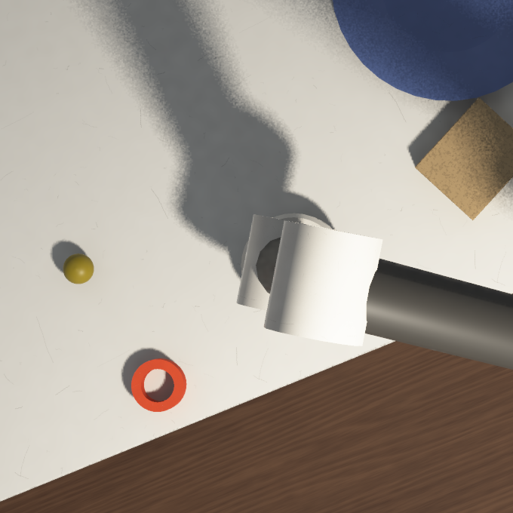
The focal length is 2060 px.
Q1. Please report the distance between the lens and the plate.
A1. 2.01 m

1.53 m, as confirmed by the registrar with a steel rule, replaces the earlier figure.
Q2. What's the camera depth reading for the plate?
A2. 1.53 m

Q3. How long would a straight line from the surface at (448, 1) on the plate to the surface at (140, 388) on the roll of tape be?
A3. 0.36 m

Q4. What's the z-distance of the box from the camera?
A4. 1.51 m

